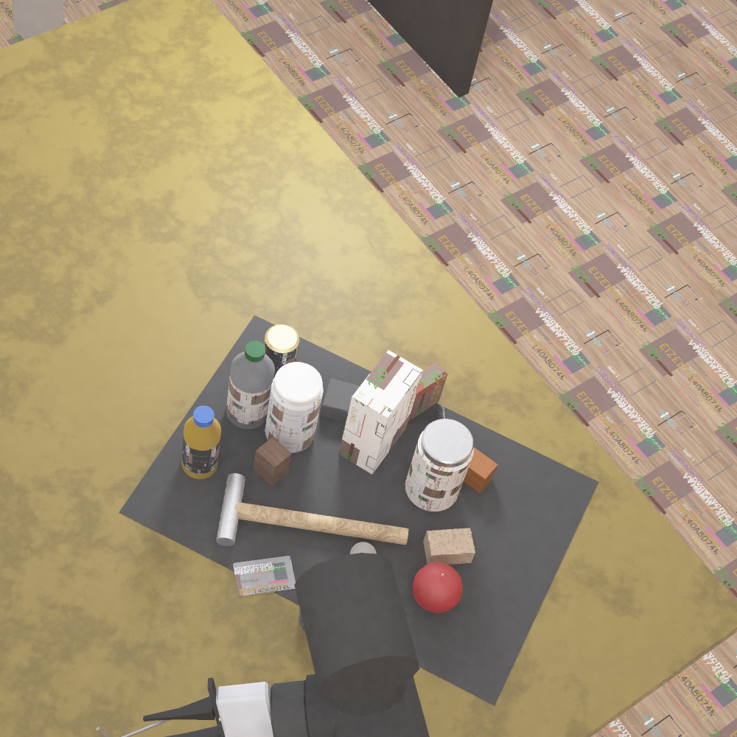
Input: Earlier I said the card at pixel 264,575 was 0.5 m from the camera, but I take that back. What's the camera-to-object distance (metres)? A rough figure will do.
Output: 2.2 m.
